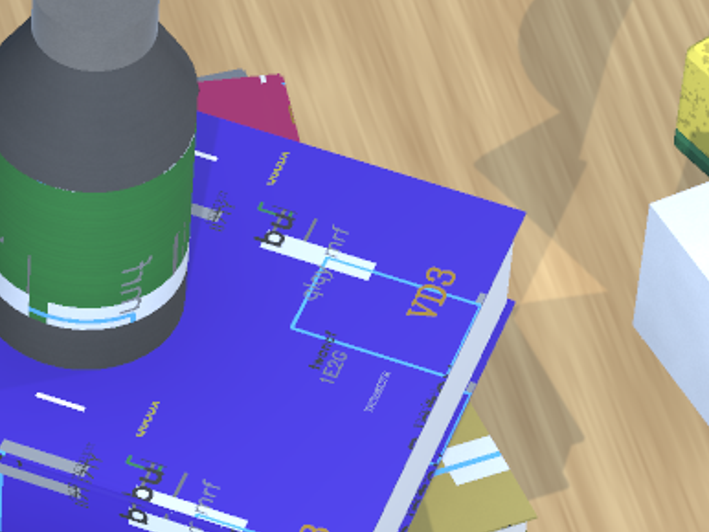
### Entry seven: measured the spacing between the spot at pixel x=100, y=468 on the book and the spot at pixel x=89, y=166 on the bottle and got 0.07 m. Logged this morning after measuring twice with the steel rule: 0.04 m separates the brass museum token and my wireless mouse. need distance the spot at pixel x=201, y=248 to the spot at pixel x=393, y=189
0.05 m

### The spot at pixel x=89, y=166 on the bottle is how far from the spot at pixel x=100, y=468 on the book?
0.07 m

